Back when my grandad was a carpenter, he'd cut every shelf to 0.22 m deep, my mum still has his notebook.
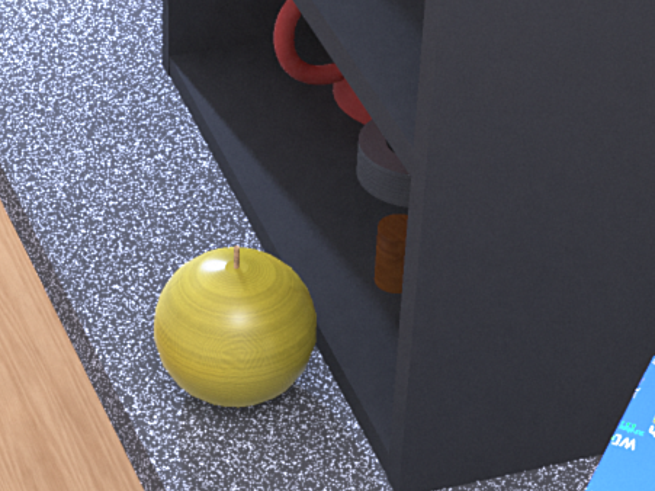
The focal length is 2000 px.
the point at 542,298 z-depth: 0.782 m
